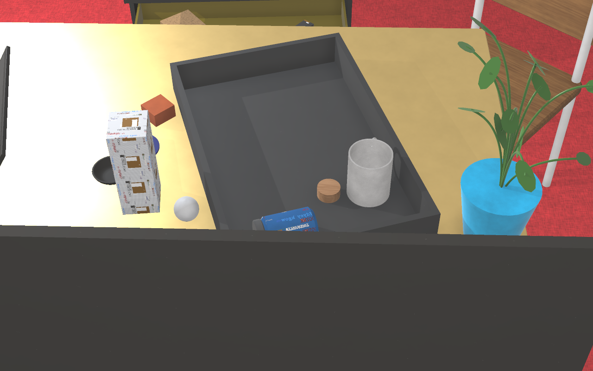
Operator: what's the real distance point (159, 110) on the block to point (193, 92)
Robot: 0.12 m
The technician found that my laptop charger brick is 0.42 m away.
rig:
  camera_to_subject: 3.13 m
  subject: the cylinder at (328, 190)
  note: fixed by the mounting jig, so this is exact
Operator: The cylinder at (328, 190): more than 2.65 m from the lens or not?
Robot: yes
